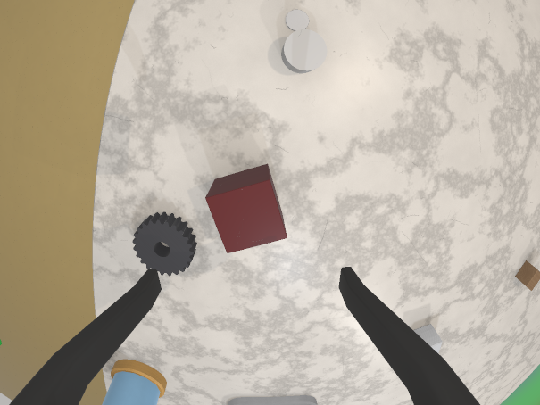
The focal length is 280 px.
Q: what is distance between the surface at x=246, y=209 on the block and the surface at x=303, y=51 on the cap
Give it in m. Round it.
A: About 0.13 metres.
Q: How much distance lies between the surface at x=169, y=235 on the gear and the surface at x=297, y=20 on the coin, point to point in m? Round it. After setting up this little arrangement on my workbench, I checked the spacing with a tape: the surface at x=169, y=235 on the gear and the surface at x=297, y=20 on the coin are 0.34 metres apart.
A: 0.34 metres.
